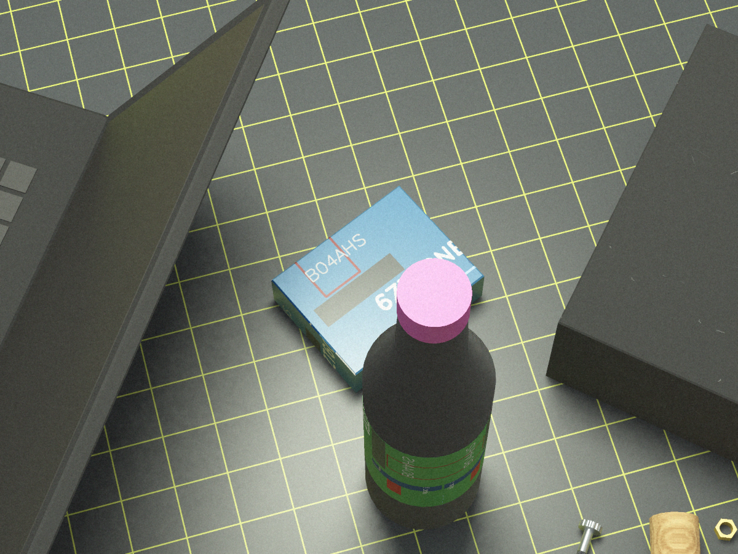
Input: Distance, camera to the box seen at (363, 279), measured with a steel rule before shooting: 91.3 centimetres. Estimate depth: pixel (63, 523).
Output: Depth: 88.6 centimetres.
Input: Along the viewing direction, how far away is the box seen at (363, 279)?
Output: That's 91.3 centimetres.
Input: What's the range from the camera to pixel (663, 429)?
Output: 90.3 centimetres from the camera.
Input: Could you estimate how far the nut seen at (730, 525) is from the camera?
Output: The camera is 88 centimetres from the nut seen at (730, 525).
